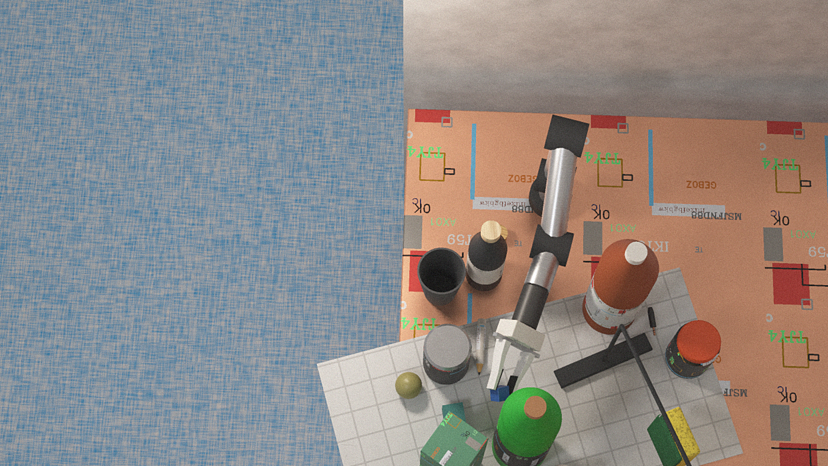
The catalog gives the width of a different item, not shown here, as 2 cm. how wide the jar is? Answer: The jar: about 7 cm.
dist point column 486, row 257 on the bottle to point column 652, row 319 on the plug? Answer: It's about 32 cm.
